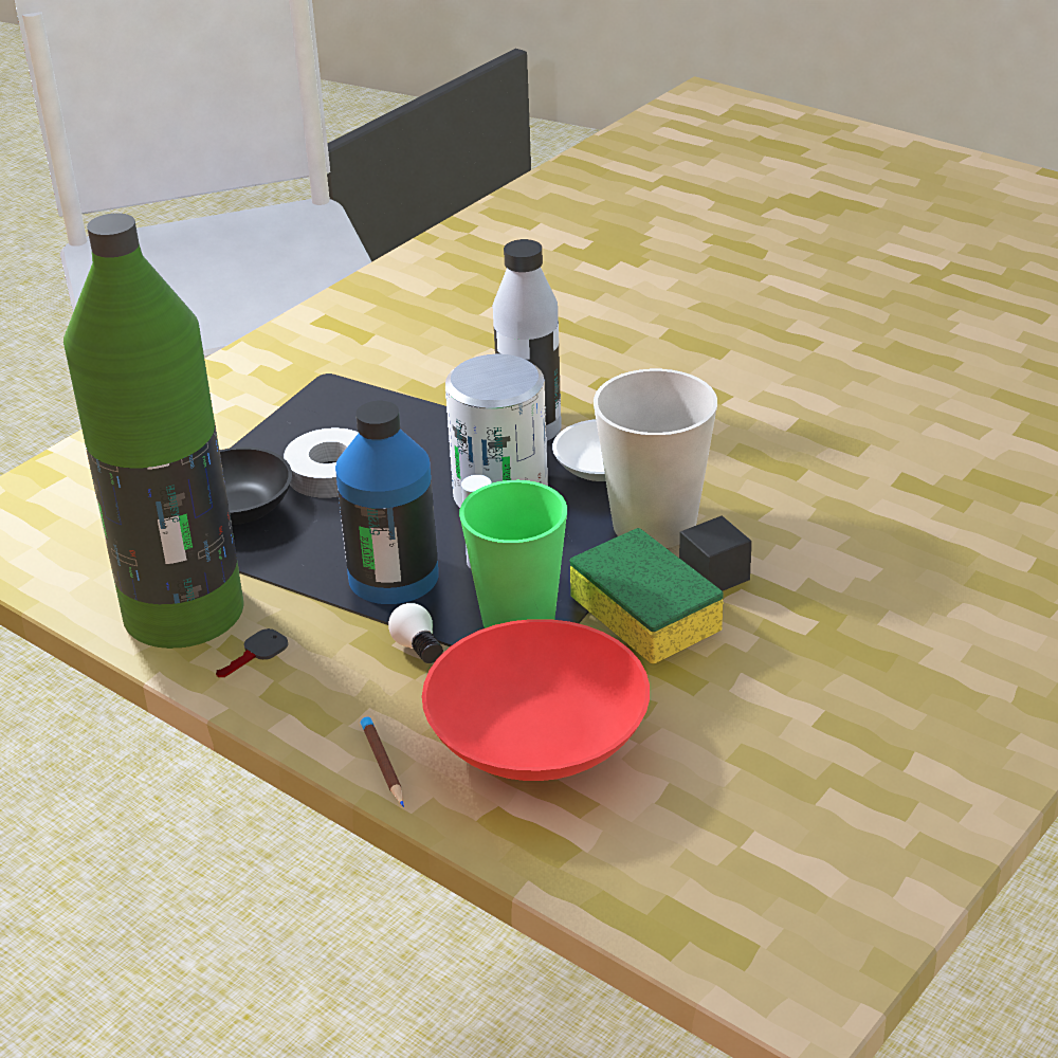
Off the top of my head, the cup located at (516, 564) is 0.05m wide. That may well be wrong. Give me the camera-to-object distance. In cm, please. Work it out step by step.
Actual size ≈ 6.4 cm
Edge pixels: (469, 557), (562, 546)
Apparent size = √((562 - 469)² + (557 - 546)²) = 94 px
Focal length ≈ 1830 px
Distance from the camera = focal length × actual size / apparent size = 1830 × 6.4 / 94 = 124.6 cm
